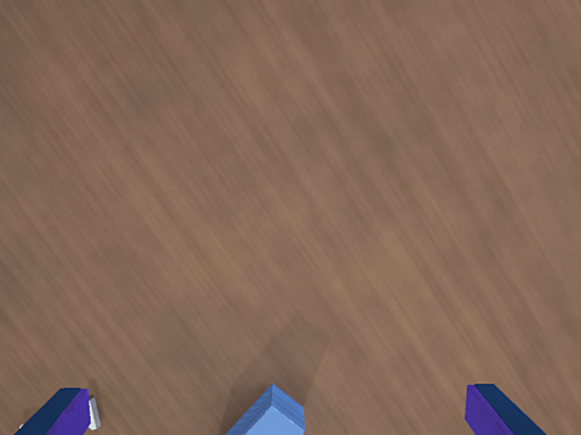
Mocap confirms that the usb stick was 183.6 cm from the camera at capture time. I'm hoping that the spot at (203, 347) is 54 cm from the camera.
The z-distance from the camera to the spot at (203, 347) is 24.6 cm.
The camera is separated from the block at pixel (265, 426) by 23 cm.
